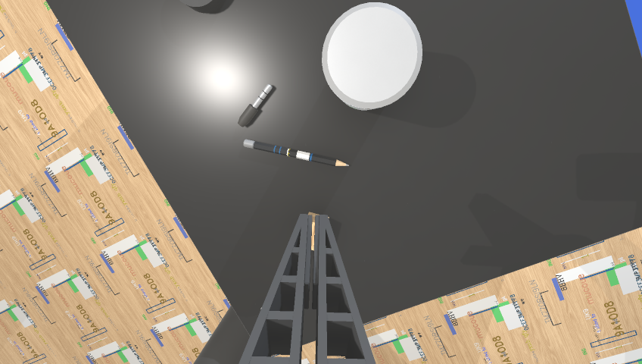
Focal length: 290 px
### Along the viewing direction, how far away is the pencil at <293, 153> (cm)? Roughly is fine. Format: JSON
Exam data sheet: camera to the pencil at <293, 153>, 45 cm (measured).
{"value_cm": 45}

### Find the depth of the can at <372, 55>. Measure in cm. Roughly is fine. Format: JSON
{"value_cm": 26}

